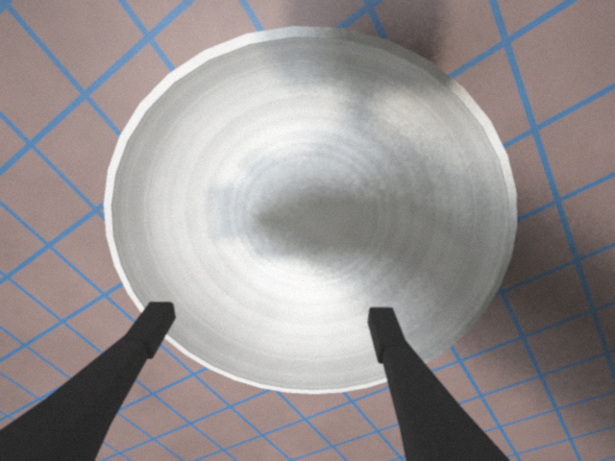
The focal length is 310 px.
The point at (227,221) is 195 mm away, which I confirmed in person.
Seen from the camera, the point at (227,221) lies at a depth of 195 mm.
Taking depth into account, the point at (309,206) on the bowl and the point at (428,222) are 70 mm apart.
